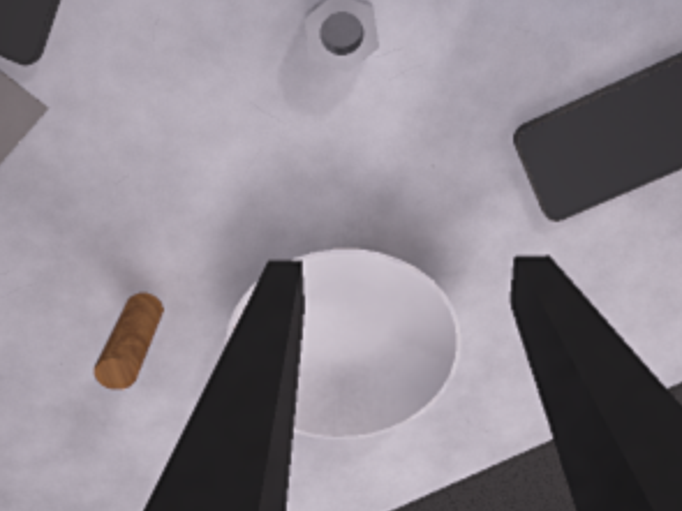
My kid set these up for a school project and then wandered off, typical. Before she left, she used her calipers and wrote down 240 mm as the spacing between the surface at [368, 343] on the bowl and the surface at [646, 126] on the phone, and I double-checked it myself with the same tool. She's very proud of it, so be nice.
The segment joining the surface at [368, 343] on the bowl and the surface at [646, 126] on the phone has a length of 240 mm.
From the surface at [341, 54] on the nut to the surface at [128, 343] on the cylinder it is 219 mm.
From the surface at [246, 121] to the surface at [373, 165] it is 85 mm.
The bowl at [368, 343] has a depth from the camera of 464 mm.
